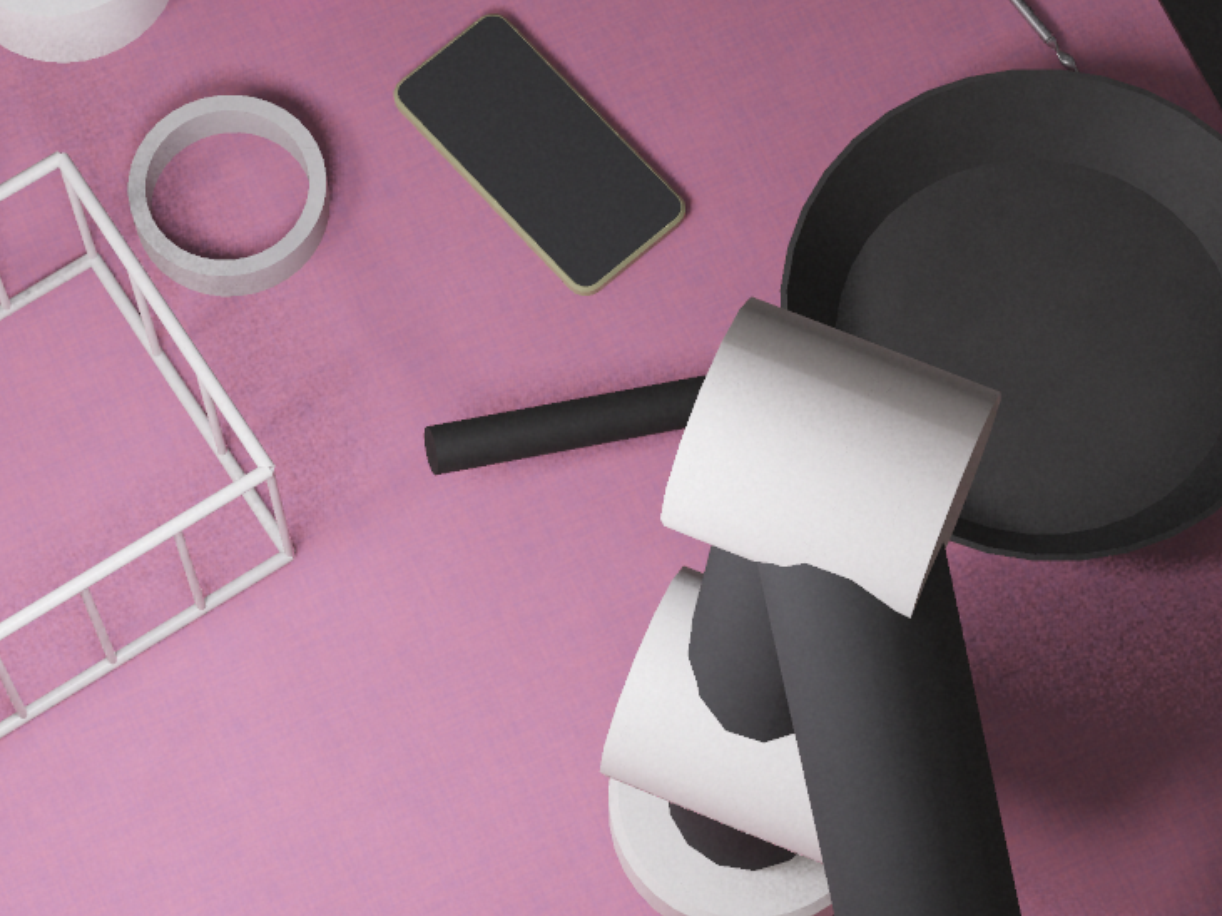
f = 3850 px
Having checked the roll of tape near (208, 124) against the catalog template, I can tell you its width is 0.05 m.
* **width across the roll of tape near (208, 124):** 0.05 m
